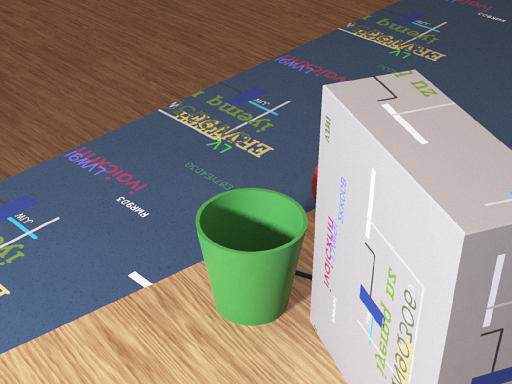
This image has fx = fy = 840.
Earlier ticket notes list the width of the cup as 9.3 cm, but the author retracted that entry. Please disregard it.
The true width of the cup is 7 cm.
